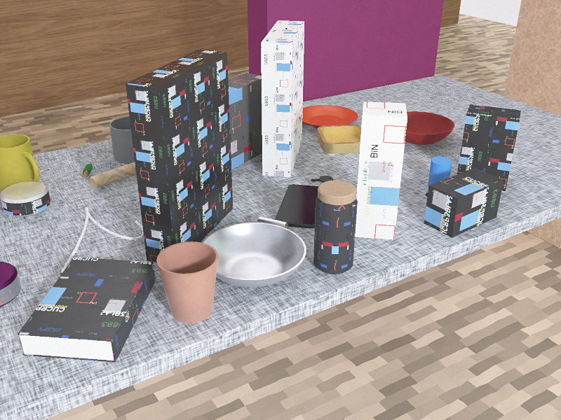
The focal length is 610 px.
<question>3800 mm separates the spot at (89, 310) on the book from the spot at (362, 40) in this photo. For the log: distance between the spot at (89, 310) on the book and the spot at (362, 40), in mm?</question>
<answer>3800 mm</answer>
